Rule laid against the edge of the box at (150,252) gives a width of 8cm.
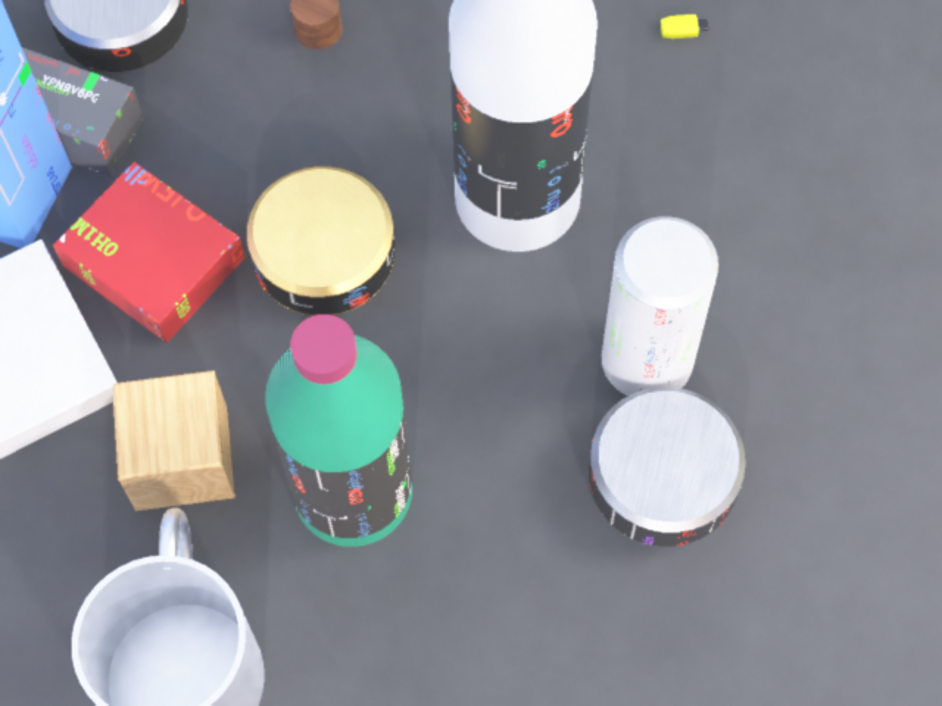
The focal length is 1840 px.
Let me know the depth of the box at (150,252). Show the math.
True span ≈ 8.0 cm (your figure)
Endpoints: (91, 206), (209, 294)
Span in the image = √((209 − 91)² + (294 − 206)²) = 147 px
Depth = focal length × true span / span in the image = 1840 × 8.0 / 147 = 100.1 cm
